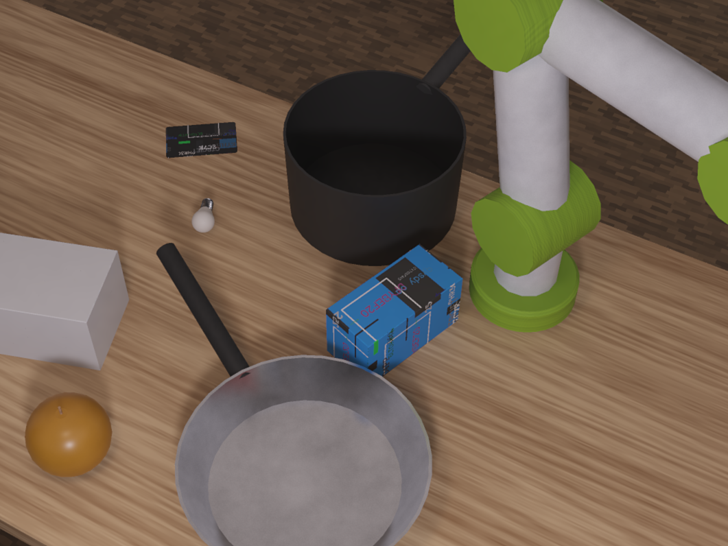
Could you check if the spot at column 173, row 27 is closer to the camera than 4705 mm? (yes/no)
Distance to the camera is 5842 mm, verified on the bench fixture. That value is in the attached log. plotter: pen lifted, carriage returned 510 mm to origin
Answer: No.
